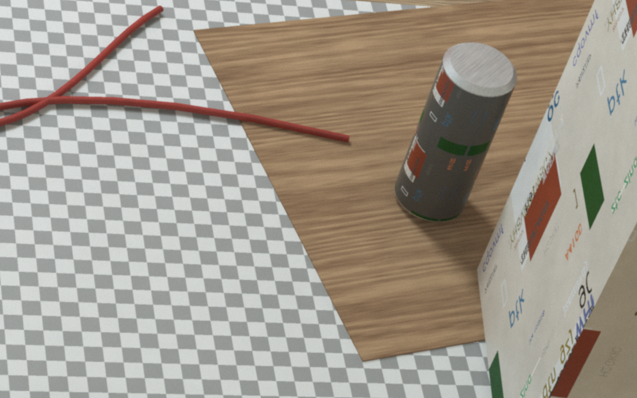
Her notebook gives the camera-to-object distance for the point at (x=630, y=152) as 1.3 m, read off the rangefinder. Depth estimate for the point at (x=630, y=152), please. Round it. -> 1.3 m
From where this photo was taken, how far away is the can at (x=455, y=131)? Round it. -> 1.6 m
